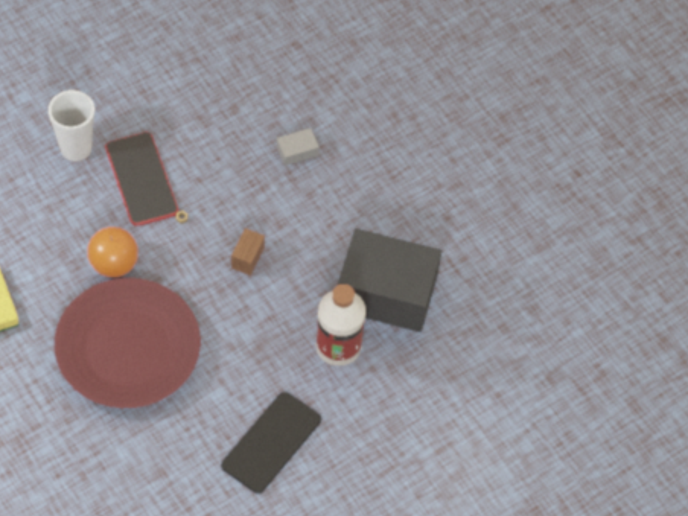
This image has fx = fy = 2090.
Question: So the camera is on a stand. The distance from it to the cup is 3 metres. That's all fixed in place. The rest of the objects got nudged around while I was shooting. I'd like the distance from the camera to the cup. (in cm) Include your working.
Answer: Depth = 300.0 cm, as given
No estimate is needed, so the answer is 300.0 cm.
